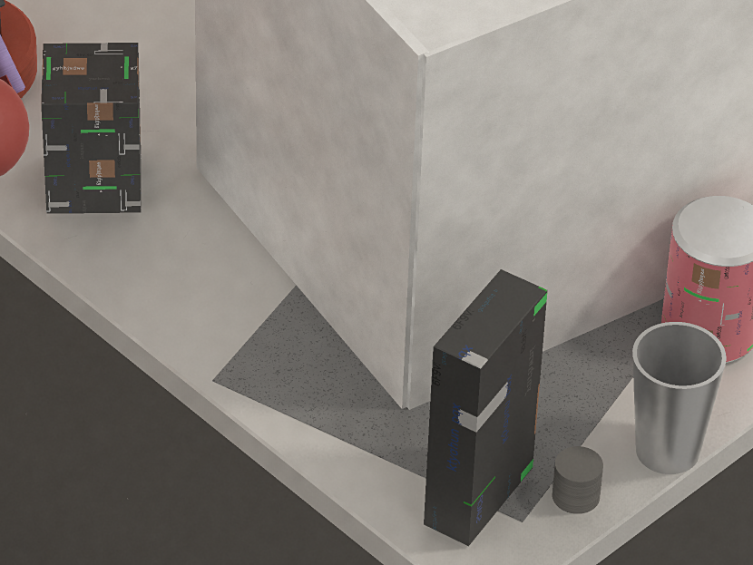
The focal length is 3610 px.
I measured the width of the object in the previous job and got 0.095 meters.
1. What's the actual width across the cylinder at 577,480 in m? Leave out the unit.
0.03
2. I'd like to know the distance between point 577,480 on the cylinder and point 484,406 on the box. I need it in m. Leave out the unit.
0.13
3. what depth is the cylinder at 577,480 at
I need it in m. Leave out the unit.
2.56
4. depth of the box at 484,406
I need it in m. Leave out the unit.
2.47
